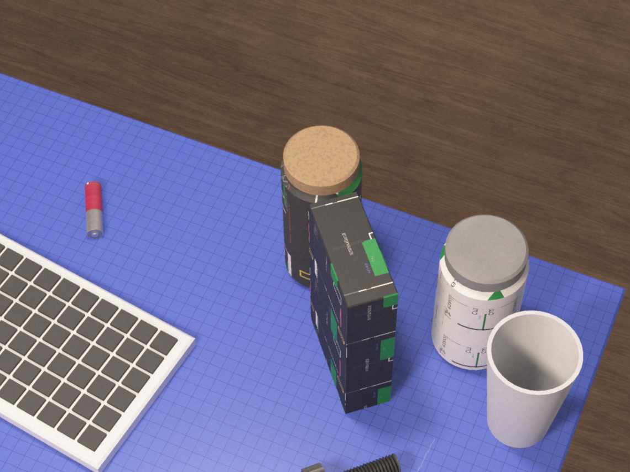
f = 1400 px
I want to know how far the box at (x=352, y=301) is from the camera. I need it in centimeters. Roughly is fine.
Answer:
95 cm
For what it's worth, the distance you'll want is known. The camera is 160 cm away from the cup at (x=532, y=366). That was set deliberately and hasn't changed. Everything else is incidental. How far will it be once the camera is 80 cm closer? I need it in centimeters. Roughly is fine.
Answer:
80 cm
